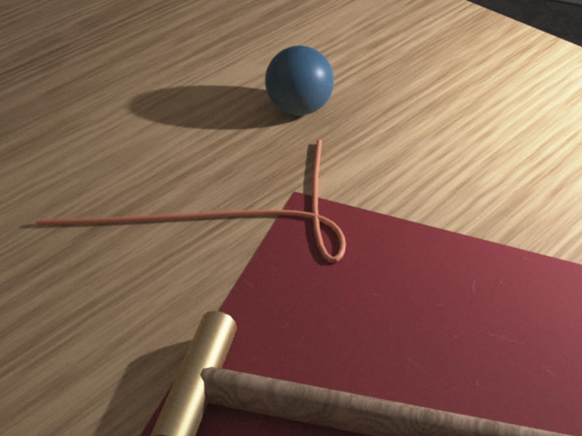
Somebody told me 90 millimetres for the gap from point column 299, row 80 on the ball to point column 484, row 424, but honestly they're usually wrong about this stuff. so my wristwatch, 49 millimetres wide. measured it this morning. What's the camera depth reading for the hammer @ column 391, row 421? 604 millimetres.
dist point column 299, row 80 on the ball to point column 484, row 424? 386 millimetres.
